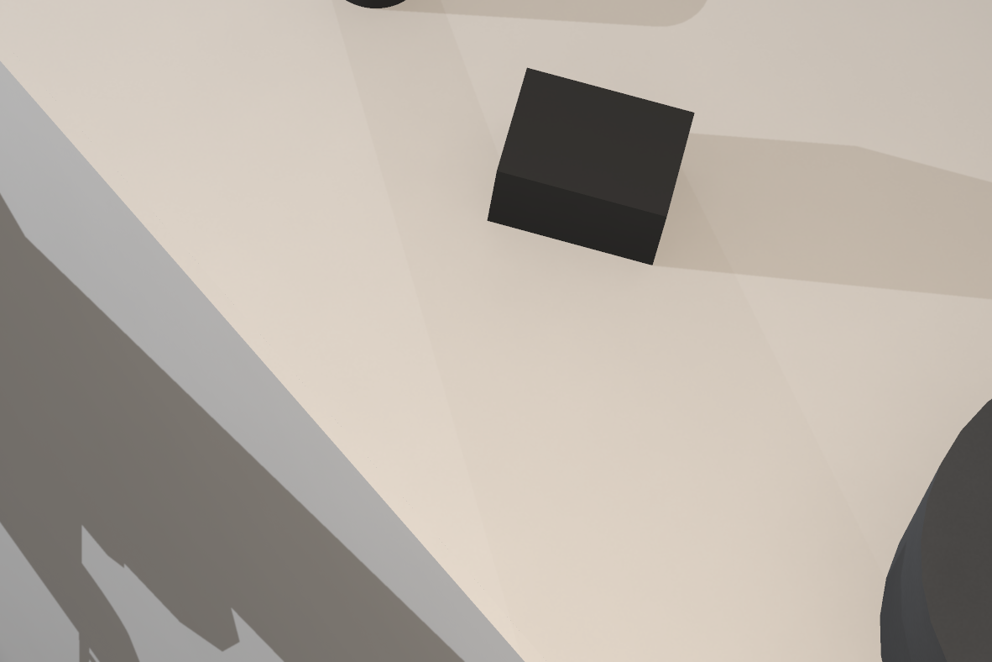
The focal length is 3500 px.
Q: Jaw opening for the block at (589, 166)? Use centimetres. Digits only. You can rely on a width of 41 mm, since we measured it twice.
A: 4.1
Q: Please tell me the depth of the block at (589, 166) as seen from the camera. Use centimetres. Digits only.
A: 82.7
